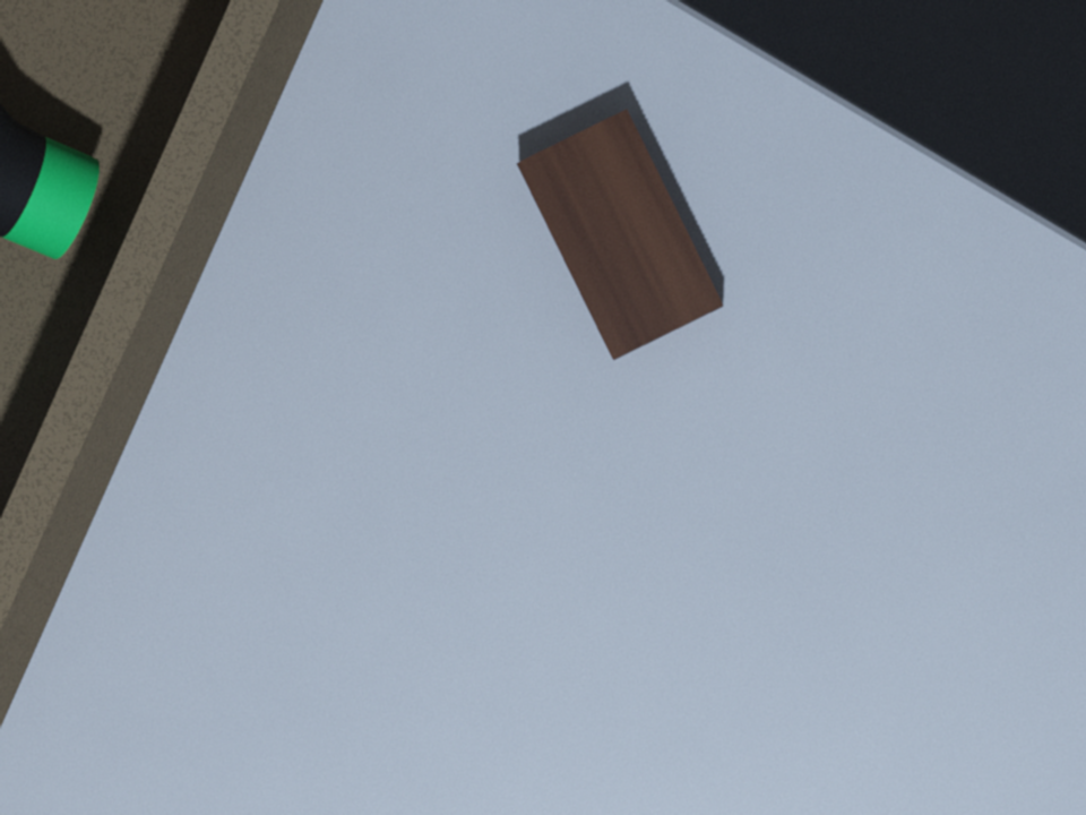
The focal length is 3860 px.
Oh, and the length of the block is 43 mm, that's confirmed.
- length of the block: 43 mm
